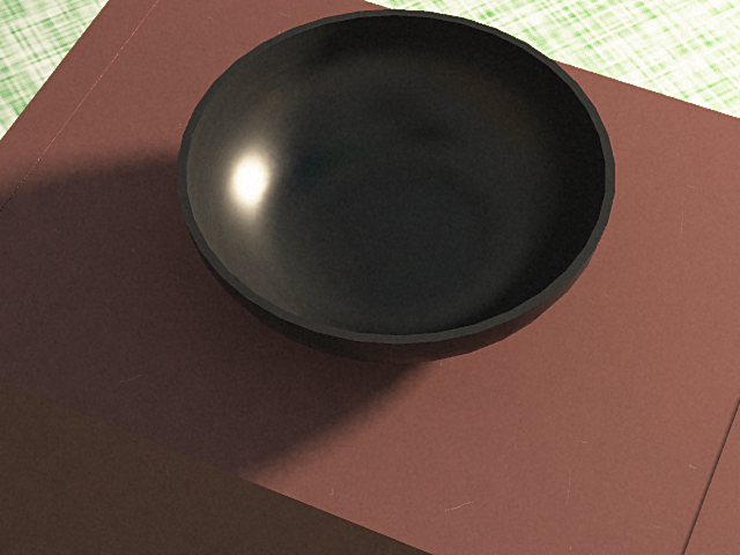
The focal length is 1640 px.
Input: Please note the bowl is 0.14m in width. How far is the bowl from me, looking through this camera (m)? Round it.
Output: 0.58
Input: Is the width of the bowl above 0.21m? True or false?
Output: False
